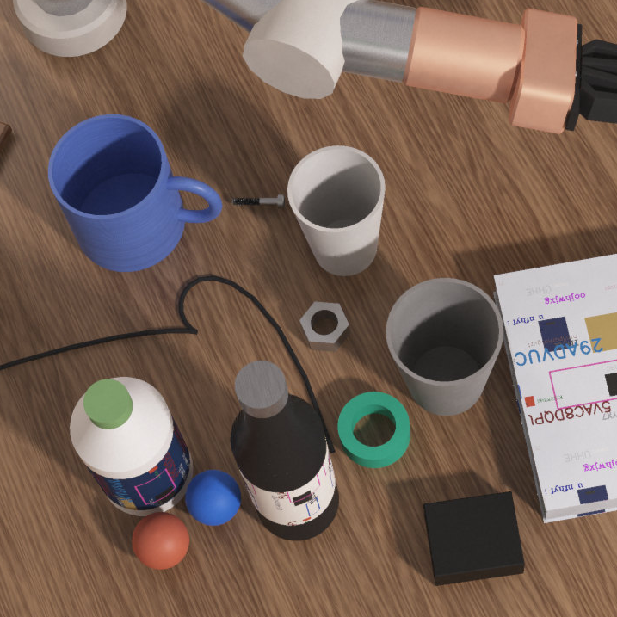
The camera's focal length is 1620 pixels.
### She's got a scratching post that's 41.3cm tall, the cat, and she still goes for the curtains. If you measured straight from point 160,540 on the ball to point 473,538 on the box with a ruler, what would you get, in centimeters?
21.5cm

